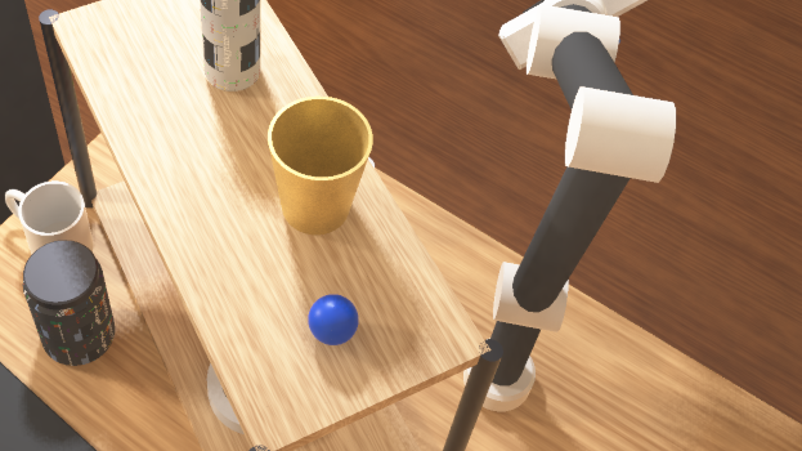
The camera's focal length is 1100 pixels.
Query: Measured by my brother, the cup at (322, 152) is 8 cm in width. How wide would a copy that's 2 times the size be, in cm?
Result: 16 cm
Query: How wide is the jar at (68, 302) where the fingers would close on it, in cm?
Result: 7.6 cm
